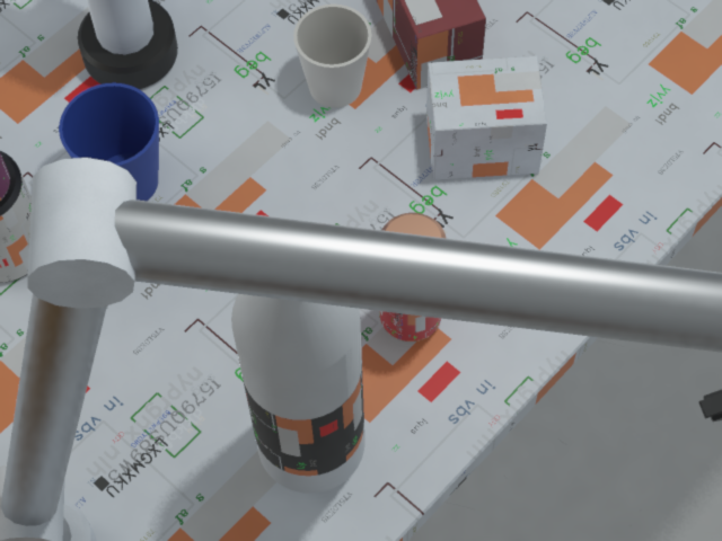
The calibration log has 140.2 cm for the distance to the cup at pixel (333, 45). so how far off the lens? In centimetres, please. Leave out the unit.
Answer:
140.2
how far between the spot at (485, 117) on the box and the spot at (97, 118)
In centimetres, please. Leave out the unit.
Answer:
33.7
